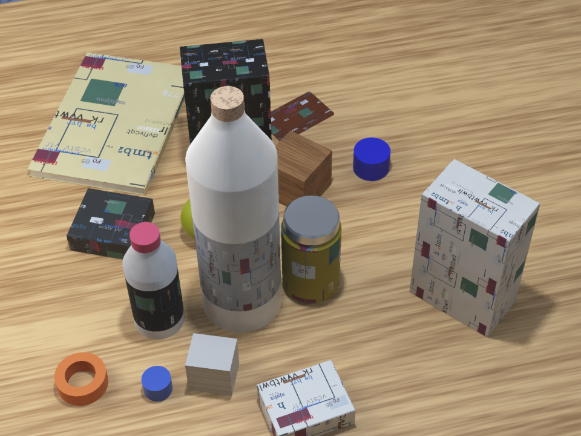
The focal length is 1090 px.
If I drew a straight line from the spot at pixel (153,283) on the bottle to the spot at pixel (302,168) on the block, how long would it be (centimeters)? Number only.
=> 25
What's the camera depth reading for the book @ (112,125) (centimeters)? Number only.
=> 138
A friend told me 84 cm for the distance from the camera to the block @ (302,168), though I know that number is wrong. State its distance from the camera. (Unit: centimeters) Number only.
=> 126
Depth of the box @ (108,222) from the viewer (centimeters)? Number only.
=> 125
